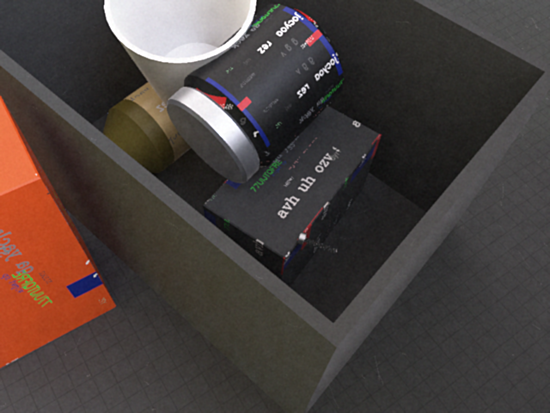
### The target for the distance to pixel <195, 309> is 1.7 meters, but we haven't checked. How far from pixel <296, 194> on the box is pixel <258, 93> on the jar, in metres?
About 0.077 meters, straight-line.

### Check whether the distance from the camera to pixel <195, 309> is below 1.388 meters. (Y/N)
Y

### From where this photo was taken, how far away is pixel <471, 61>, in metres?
About 0.308 meters.

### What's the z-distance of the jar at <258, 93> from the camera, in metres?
0.297 meters from the camera.

